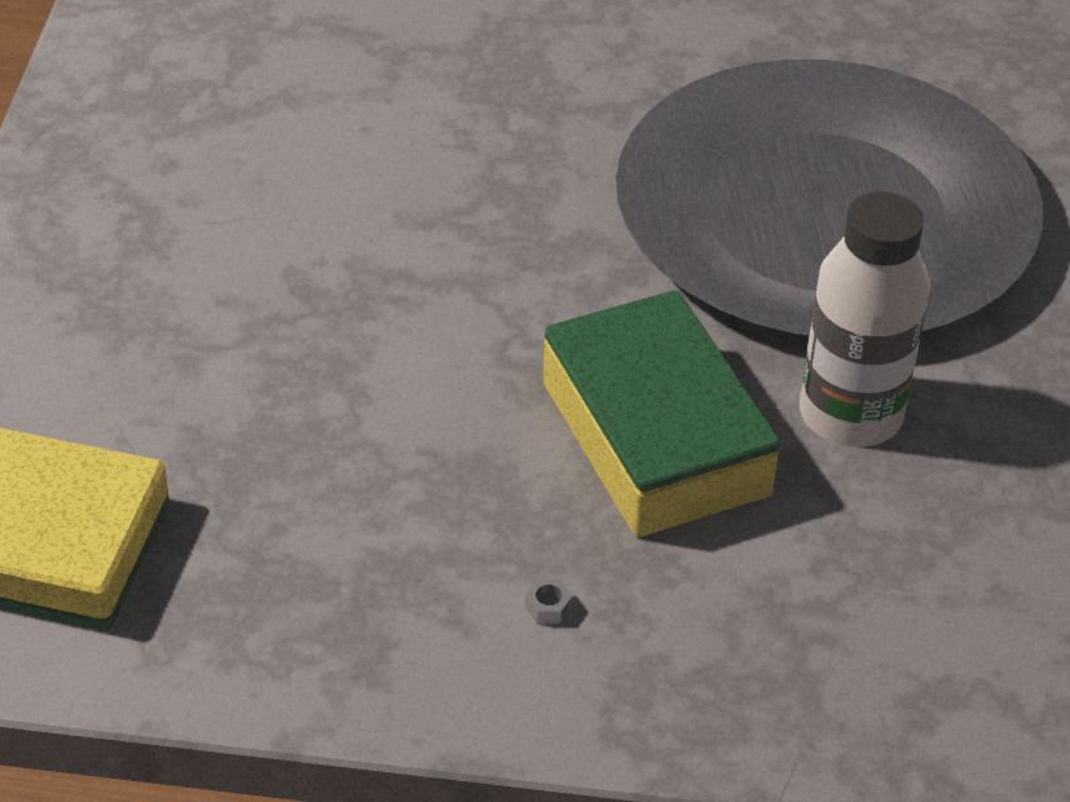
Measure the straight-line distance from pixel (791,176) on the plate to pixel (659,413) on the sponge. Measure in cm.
20.2 cm
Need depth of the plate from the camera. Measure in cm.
109.8 cm
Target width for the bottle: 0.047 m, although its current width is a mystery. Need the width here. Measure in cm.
4.4 cm
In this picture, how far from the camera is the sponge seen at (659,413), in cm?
94.6 cm
